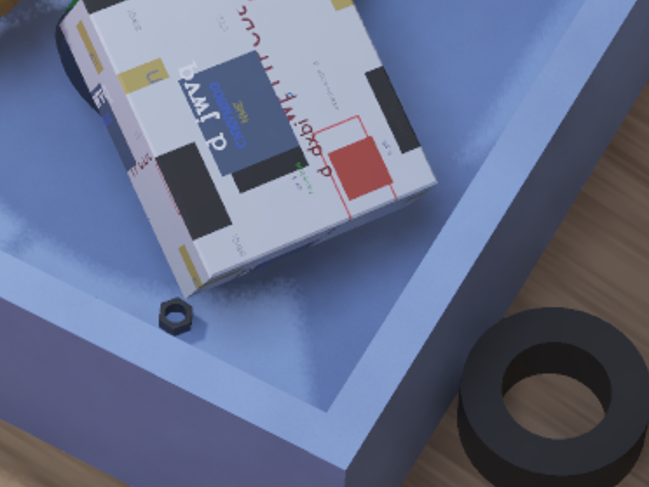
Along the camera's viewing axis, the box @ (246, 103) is 104.7 centimeters out.
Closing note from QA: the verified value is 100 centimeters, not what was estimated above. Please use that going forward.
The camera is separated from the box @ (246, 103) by 100 centimeters.
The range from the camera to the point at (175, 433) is 98.6 centimeters.
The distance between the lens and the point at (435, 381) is 100.8 centimeters.
